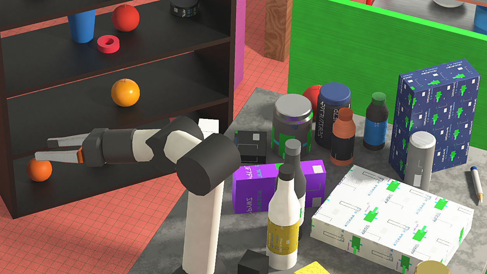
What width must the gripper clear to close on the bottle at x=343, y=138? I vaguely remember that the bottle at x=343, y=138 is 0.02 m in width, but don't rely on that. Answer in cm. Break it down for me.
Depth ≈ 298.3 cm
Endpoints: (332, 135), (354, 138)
Apparent span = √((354 - 332)² + (138 - 135)²) = 22 px
Focal length ≈ 1440 px
Physical span = depth · apparent span / focal length = 298.3 · 22 / 1440 = 4.6 cm
